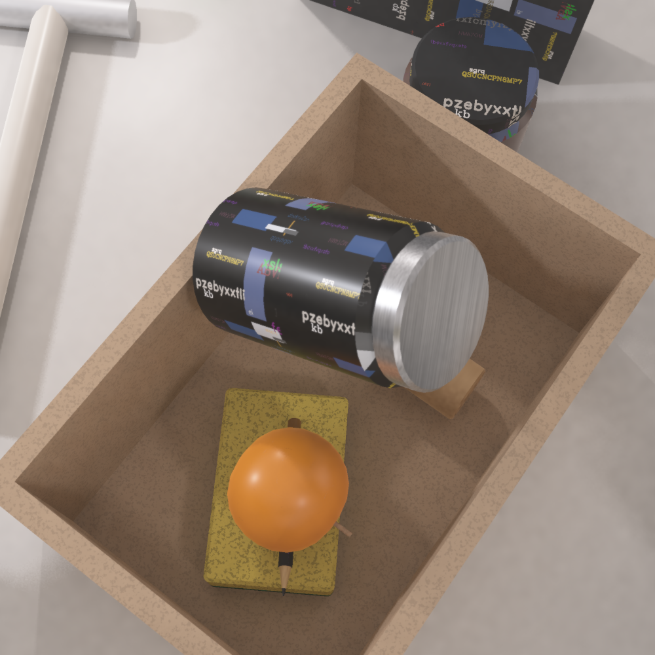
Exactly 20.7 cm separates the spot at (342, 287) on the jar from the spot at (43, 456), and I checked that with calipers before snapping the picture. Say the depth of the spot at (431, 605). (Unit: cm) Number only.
51.9
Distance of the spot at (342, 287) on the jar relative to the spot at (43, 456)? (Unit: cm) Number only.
20.7
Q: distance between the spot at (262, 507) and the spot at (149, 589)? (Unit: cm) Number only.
7.9
